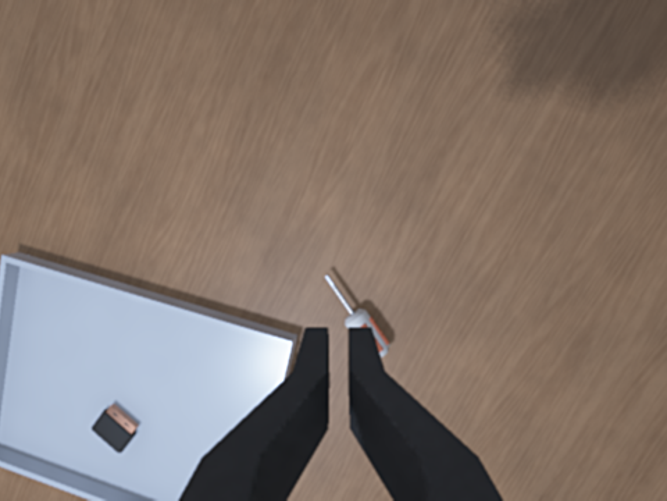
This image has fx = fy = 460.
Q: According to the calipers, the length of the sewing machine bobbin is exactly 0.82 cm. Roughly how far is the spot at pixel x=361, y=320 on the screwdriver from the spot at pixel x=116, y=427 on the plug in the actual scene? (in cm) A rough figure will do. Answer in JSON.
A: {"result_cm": 25}
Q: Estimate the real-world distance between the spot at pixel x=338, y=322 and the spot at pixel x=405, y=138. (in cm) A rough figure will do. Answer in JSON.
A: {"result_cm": 16}
